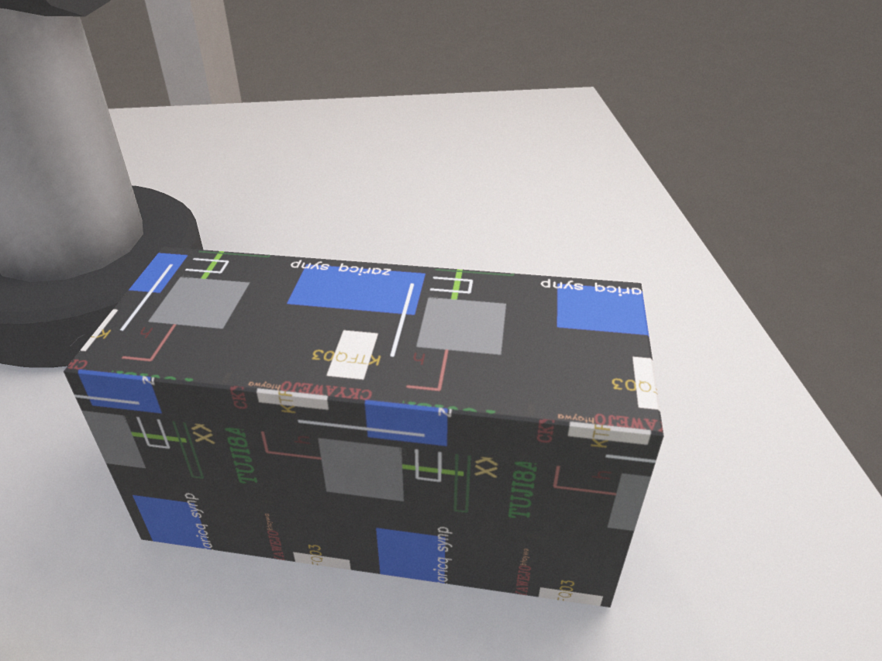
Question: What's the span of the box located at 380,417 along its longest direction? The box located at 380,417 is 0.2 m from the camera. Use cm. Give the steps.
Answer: Depth = 20.0 cm (as stated)
Edge pixels: (68, 365), (659, 450)
Size in the image = sqrt((659 - 68)**2 + (450 - 365)**2) = 597 px
Focal length ~ 700 px
Physical size = depth * size in the image / focal length = 20.0 * 597 / 700 = 17.1 cm
